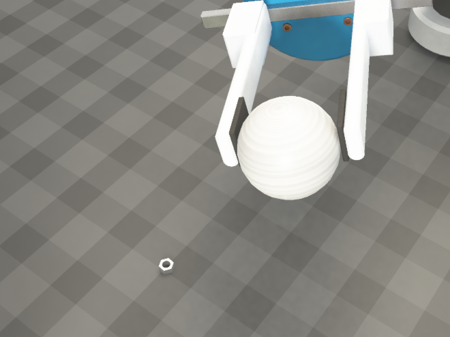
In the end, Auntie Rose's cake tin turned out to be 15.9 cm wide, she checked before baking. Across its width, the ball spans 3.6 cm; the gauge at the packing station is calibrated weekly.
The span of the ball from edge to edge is 3.6 cm.
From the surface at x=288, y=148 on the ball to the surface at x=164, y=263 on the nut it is 25.5 cm.
